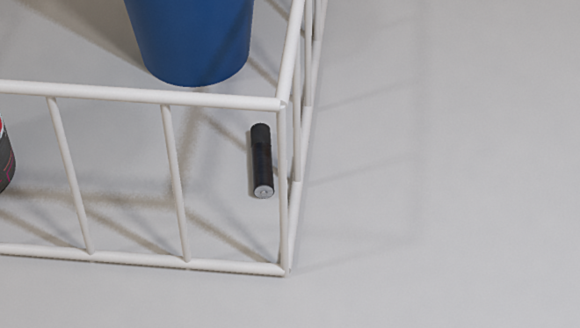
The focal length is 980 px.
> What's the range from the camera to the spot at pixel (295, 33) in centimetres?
approximately 40.2 centimetres
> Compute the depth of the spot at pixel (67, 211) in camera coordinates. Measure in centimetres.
approximately 48.5 centimetres
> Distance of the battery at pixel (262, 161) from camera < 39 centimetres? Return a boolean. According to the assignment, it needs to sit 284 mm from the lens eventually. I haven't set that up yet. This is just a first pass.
false
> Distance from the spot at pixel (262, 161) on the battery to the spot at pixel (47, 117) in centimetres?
approximately 12.5 centimetres
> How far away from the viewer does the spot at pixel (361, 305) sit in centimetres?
approximately 44.4 centimetres
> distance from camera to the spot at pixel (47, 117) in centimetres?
approximately 53 centimetres
